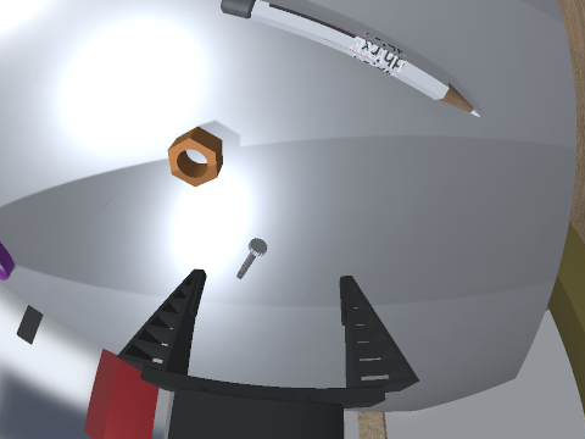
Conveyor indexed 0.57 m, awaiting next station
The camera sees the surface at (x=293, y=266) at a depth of 0.16 m.
